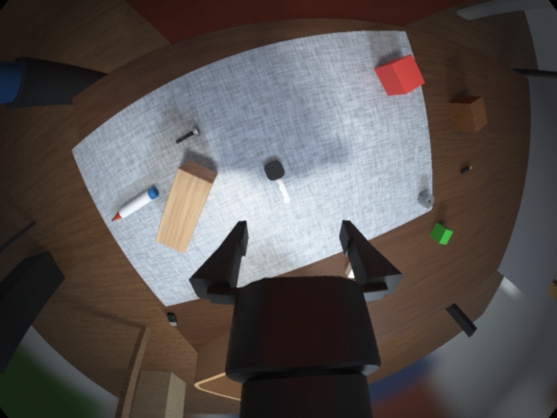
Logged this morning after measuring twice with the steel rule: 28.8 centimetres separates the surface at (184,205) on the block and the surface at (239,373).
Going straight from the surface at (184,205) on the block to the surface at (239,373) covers 28.8 centimetres.
